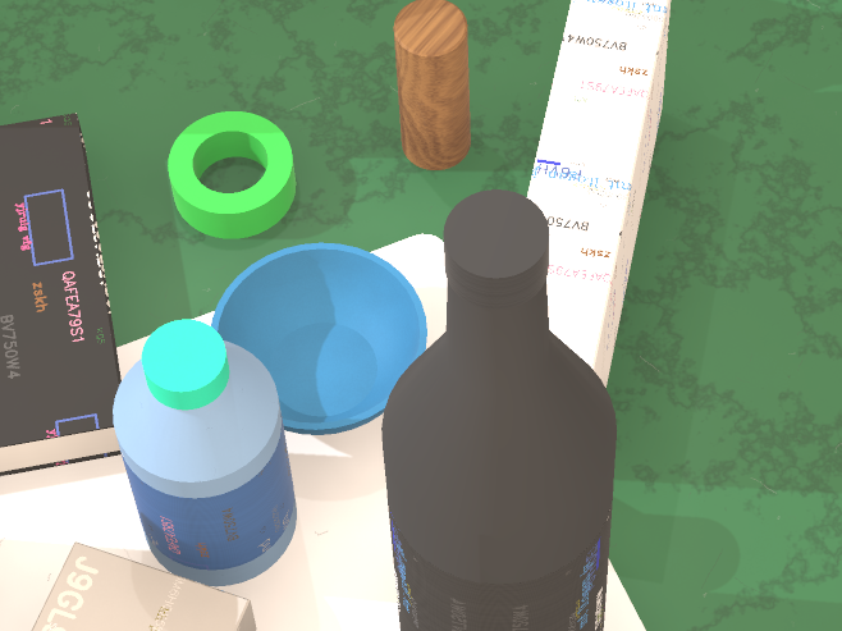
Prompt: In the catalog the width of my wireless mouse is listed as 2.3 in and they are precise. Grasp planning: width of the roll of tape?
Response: 2 in

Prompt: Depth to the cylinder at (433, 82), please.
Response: 41.2 in

